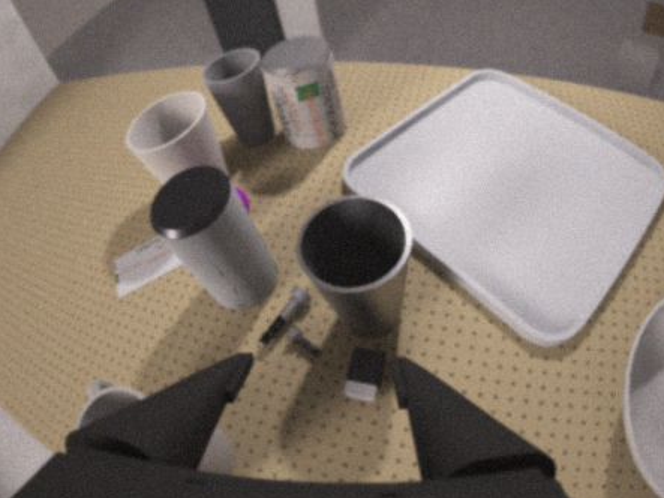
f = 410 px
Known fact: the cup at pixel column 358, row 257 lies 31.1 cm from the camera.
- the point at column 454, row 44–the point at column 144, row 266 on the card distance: 216 cm.
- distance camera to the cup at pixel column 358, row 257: 31.1 cm.
